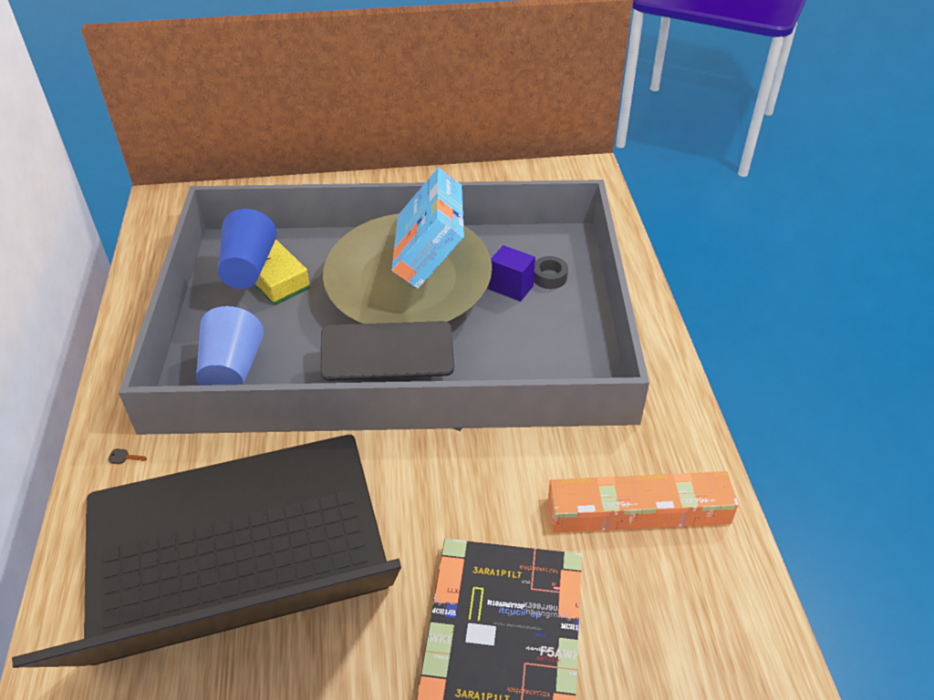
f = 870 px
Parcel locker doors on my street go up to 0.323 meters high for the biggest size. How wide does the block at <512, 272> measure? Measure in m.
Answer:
Approximately 0.06 meters.
